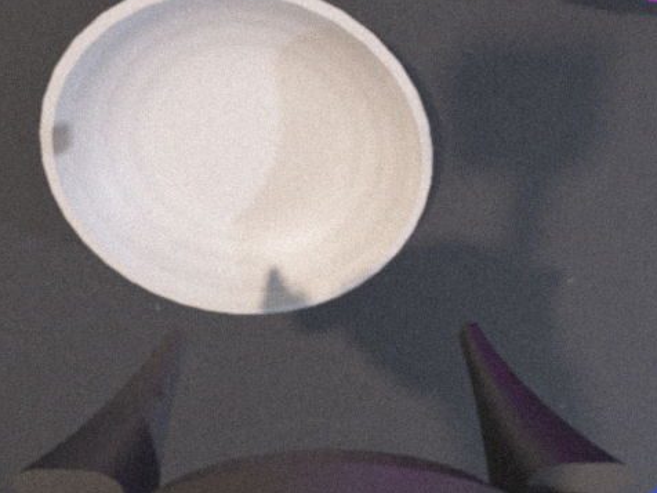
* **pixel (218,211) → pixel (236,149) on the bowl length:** 2.8 cm
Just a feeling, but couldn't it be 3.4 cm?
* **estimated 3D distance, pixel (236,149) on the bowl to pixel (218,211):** 2.8 cm
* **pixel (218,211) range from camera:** 19.2 cm
